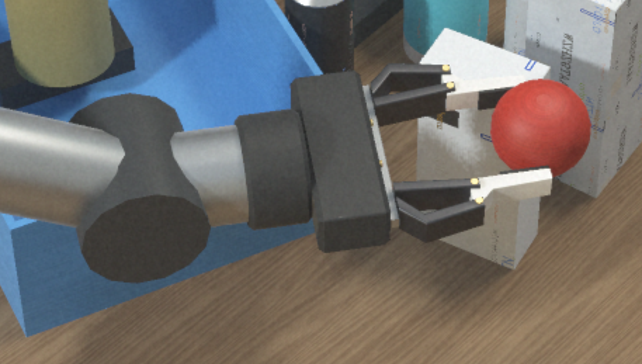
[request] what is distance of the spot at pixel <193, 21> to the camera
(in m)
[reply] About 2.07m.
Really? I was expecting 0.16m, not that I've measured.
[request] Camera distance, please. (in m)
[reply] About 2.07m.
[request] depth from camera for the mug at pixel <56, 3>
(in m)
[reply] About 1.91m.
